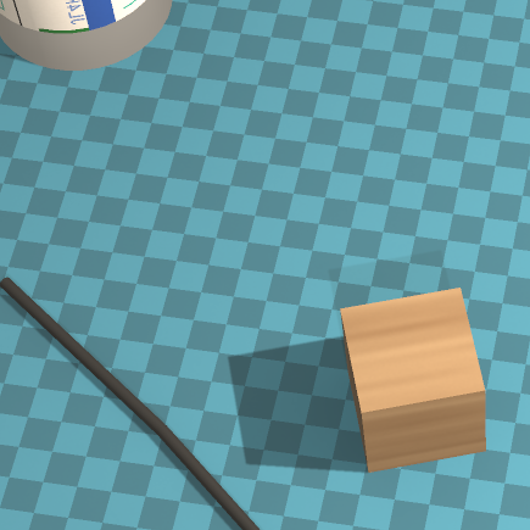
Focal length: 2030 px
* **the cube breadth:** 29mm.
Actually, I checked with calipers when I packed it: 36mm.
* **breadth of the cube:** 36mm.
